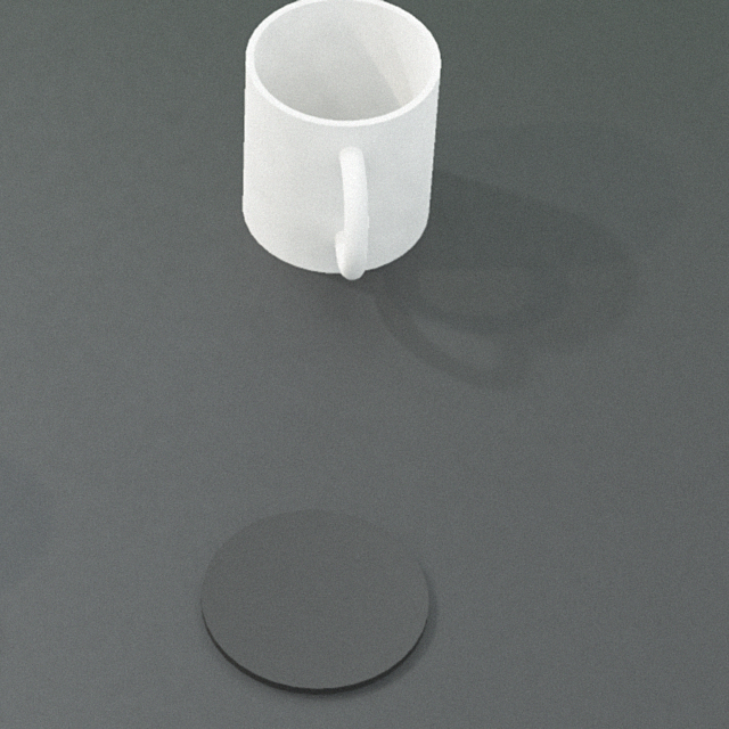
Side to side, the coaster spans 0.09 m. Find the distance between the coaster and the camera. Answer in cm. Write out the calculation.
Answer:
Physical size ≈ 9.0 cm (given)
Endpoints: (202, 591), (428, 612)
Size in the image = √((428 - 202)² + (612 - 591)²) = 227 px
Focal length ≈ 3310 px
Distance from the camera = focal length × physical size / size in the image = 3310 × 9.0 / 227 = 131.2 cm
